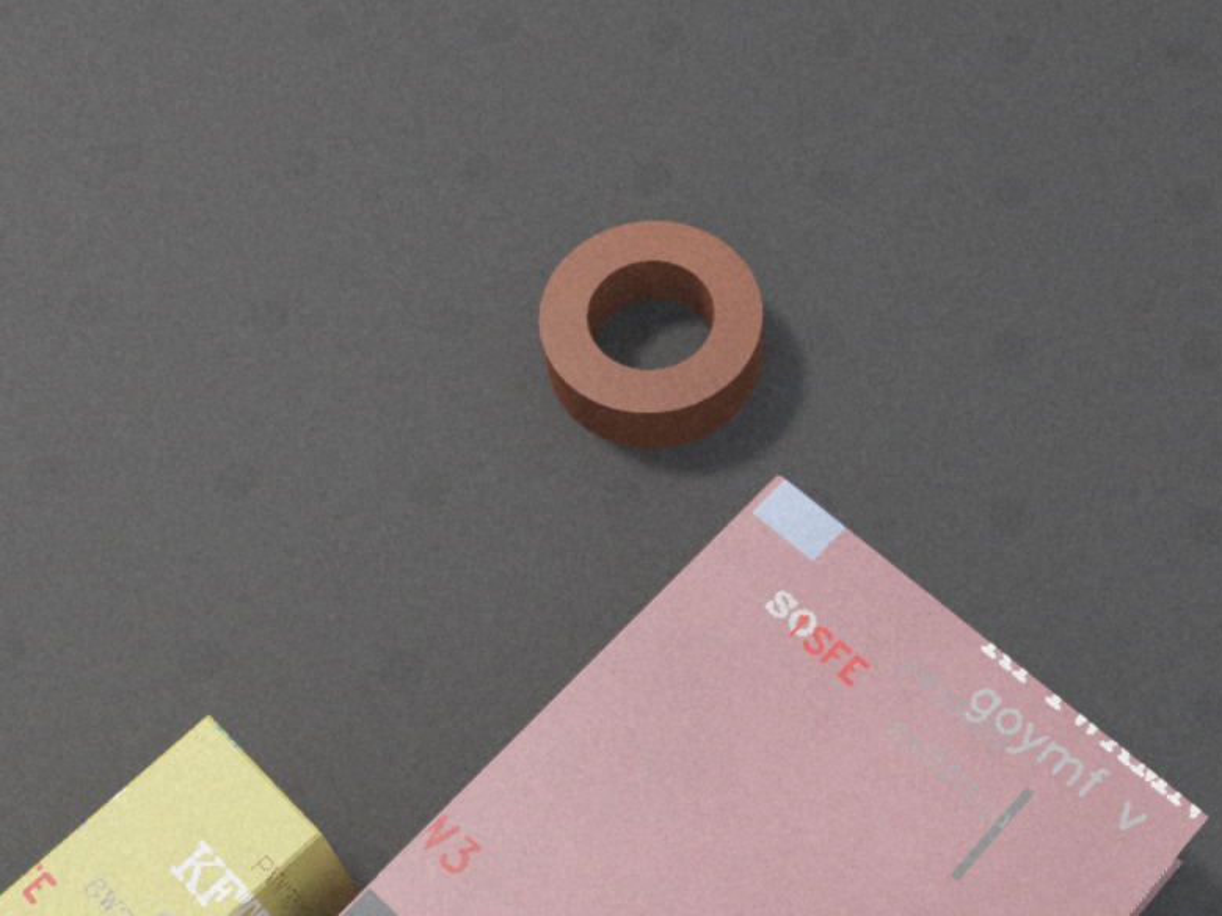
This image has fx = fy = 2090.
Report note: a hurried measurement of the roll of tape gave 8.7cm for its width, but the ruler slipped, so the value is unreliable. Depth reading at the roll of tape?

53.4cm

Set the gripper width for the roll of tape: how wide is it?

5.5cm

